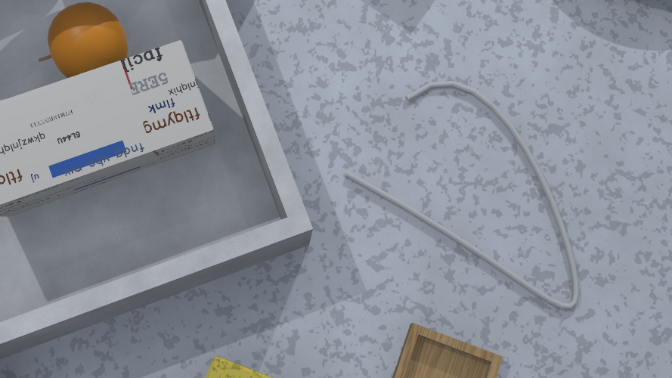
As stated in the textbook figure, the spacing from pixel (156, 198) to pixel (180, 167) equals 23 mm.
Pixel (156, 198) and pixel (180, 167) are 23 mm apart.
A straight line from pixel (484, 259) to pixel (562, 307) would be 51 mm long.
